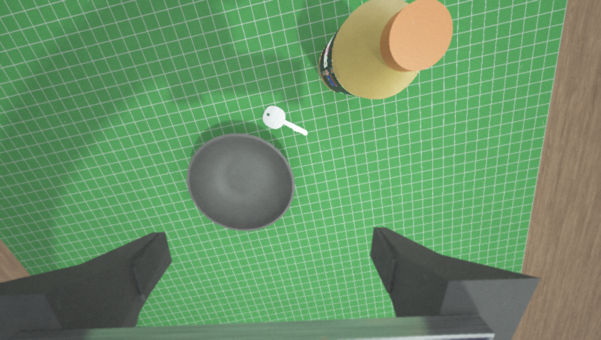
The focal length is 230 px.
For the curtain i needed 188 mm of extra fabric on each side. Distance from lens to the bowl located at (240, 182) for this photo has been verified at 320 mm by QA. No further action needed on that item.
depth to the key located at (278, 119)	291 mm.
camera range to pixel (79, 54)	263 mm.
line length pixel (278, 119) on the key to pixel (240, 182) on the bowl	104 mm.
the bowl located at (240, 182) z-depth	320 mm.
